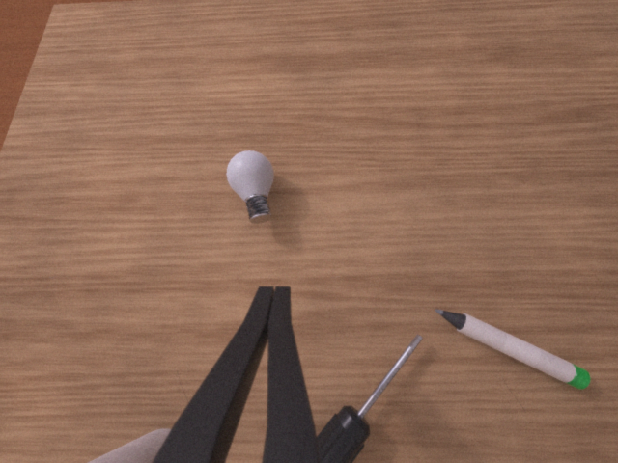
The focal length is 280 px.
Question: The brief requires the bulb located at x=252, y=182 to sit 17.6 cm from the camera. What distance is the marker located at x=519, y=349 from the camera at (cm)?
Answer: 18 cm.

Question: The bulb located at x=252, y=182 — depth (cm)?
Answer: 20.3 cm.

